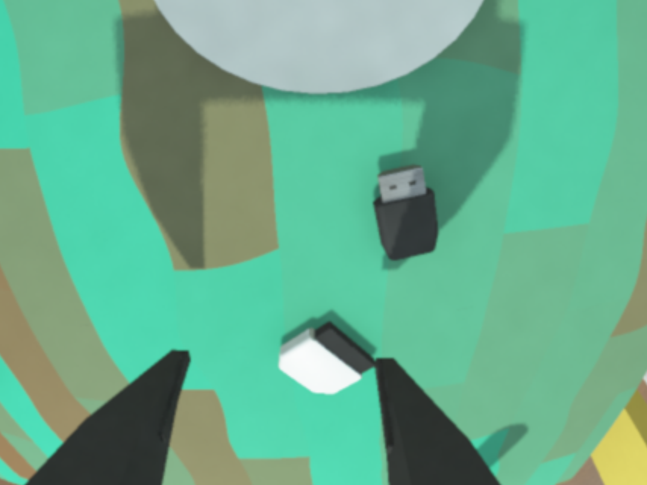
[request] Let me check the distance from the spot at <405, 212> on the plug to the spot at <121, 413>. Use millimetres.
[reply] The segment joining the spot at <405, 212> on the plug and the spot at <121, 413> has a length of 103 mm.
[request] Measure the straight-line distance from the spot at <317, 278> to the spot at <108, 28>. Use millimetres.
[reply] The vector from the spot at <317, 278> to the spot at <108, 28> has a length of 111 mm.
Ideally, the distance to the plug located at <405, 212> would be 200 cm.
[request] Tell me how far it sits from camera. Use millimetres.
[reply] The range from the camera to the plug located at <405, 212> is 124 mm.
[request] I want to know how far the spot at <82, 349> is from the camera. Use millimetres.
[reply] The camera is separated from the spot at <82, 349> by 166 mm.
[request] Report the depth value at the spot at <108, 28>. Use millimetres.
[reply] The spot at <108, 28> has a depth from the camera of 97 mm.
